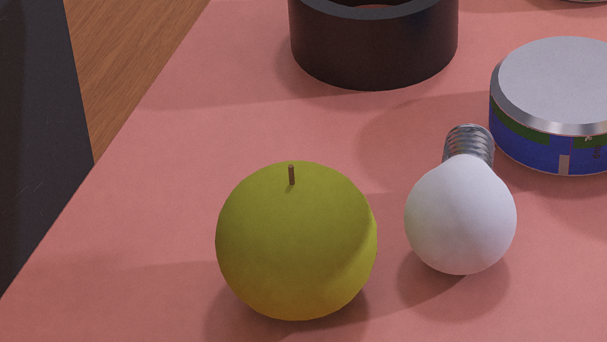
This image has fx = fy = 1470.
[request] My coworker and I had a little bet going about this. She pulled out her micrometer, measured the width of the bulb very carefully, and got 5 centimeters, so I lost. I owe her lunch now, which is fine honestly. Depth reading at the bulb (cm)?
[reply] ~67 centimeters
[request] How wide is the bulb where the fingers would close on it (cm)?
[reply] 5 centimeters
